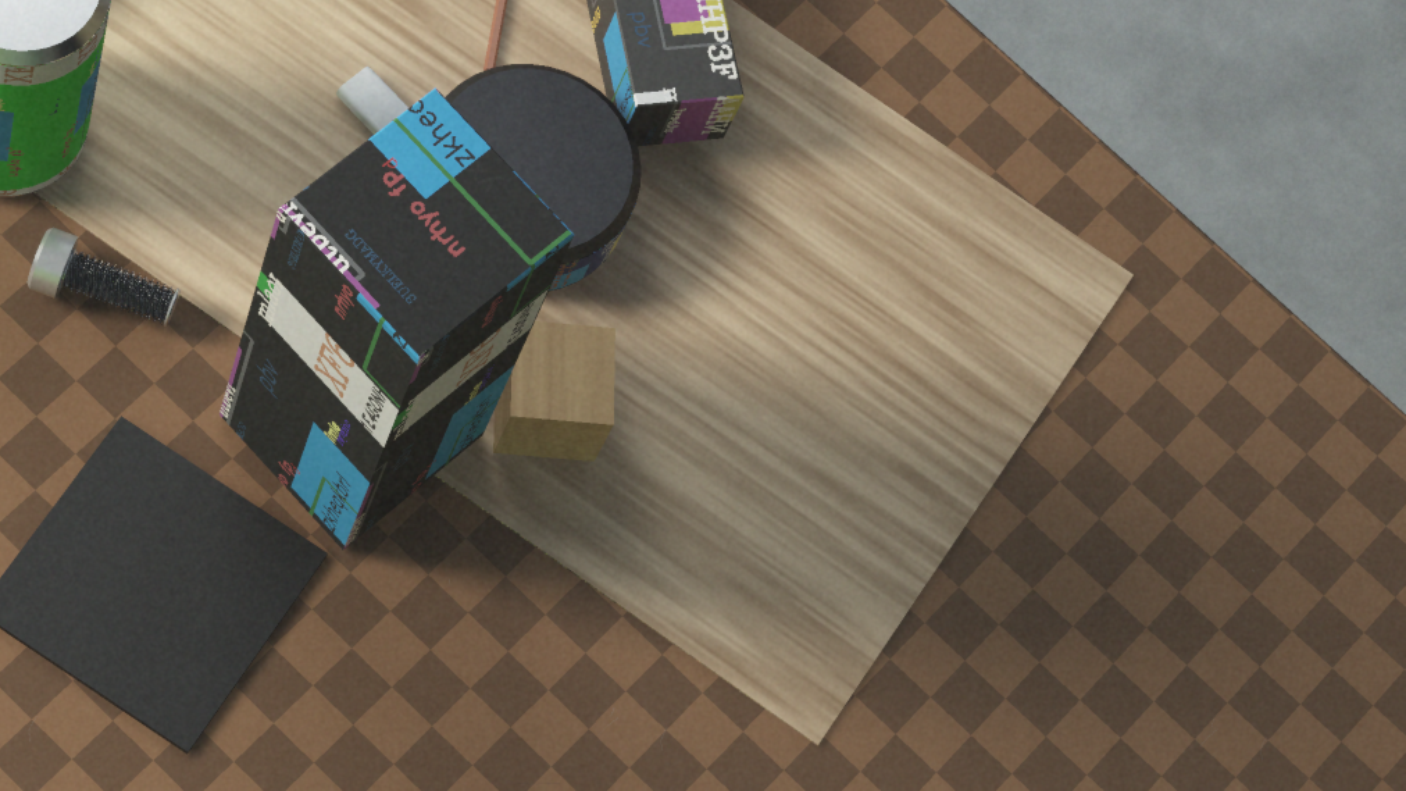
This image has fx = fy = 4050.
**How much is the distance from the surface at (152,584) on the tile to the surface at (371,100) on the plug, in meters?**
It comes to 0.21m.

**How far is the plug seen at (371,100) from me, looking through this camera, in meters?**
About 1.58m.

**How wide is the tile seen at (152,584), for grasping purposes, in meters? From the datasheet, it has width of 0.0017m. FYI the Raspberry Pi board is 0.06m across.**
It looks closer to 0.09m, so I'd double-check that 0.0017m.

